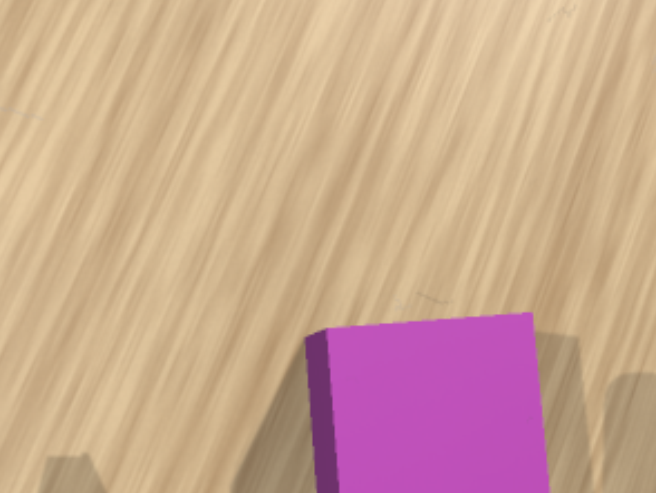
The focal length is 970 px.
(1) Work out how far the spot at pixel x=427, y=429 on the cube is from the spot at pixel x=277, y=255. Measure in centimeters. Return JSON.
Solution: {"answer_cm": 4}
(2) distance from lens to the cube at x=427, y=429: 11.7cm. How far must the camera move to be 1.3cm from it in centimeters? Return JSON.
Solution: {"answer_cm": 10.4}
